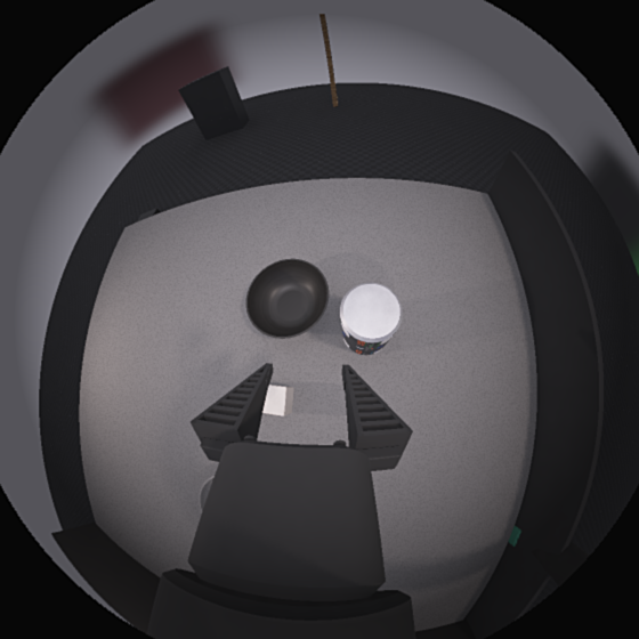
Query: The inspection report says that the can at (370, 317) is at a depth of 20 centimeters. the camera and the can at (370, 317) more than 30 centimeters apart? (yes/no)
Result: no
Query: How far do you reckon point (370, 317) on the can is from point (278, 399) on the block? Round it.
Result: 14 centimeters
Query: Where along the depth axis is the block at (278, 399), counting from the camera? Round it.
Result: 24 centimeters
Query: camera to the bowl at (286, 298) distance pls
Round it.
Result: 31 centimeters
